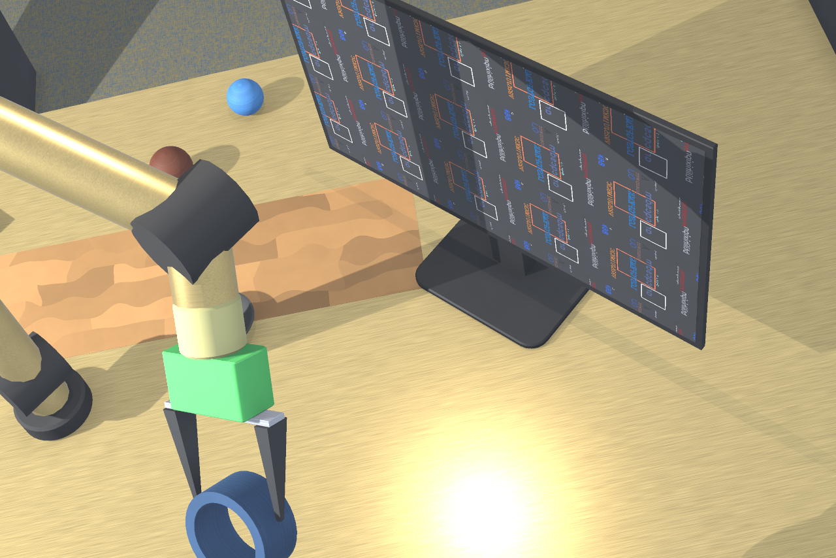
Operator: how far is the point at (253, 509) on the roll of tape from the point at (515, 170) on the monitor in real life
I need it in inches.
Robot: 21.7 inches or so.
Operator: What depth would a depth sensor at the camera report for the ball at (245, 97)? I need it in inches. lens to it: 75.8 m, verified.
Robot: Roughly 75.8 inches. The 75.8 m figure must have the wrong number or unit.
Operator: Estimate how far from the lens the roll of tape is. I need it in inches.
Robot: Its depth is about 45.1 inches.
